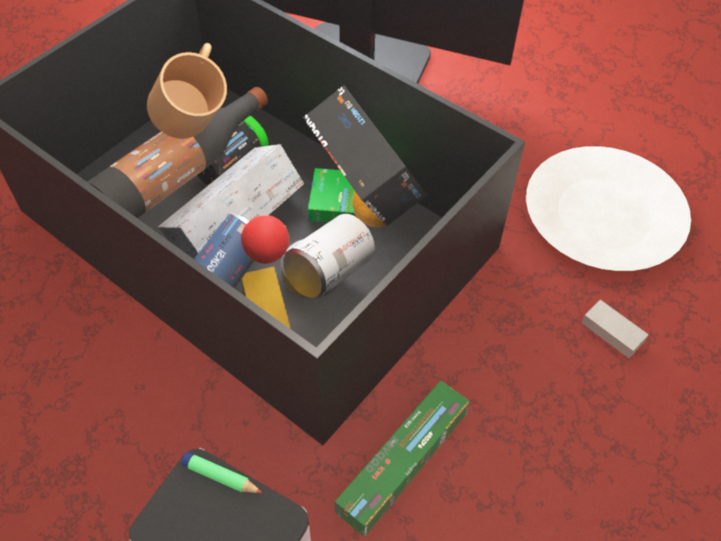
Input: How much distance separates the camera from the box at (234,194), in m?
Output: 1.132 metres
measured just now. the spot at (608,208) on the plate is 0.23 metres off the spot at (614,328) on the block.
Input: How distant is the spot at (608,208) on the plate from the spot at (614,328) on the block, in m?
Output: 0.23 metres
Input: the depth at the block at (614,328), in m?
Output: 1.102 metres
